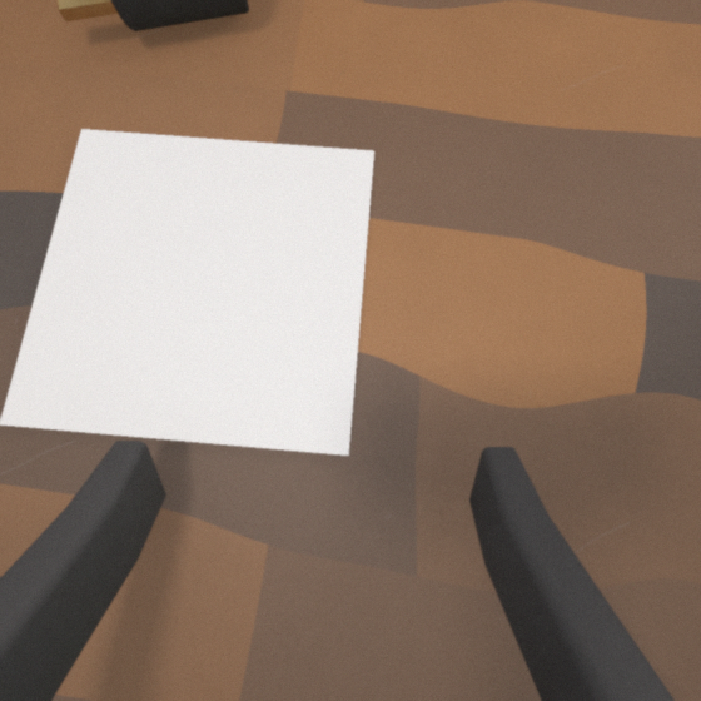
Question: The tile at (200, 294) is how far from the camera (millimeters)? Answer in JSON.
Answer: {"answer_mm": 128}

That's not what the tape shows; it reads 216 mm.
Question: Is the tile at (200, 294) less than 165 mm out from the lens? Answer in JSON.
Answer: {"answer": false}

